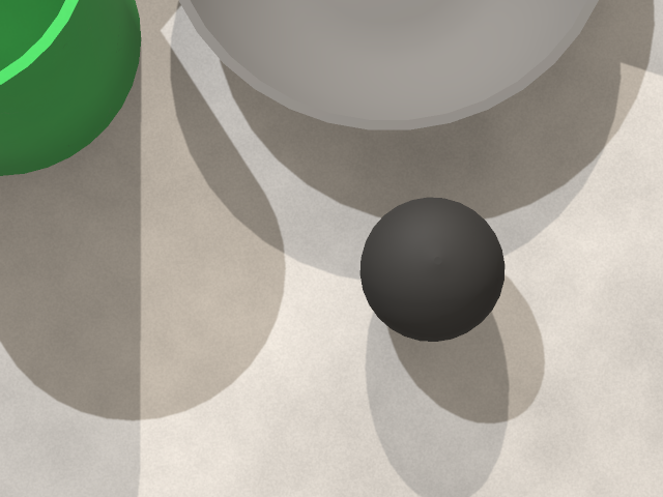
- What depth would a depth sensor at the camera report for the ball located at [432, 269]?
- 391 mm.
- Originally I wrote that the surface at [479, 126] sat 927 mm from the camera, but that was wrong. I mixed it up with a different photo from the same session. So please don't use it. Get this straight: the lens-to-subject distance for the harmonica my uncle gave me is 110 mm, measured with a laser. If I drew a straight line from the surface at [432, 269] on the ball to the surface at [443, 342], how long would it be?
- 47 mm.
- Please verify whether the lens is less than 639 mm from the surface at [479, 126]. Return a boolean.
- True
